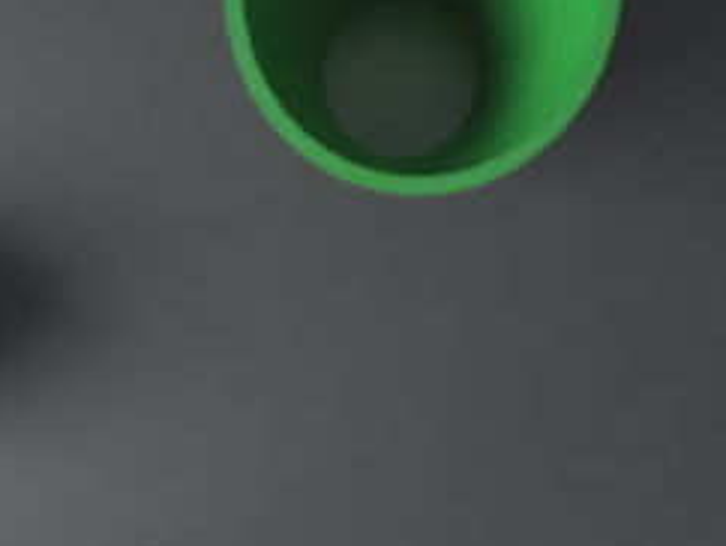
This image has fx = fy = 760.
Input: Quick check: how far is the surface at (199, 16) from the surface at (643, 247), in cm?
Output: 13.7 centimeters
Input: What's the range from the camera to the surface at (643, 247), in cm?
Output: 21.8 centimeters
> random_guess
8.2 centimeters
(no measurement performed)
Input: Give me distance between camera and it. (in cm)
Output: 21.8 centimeters
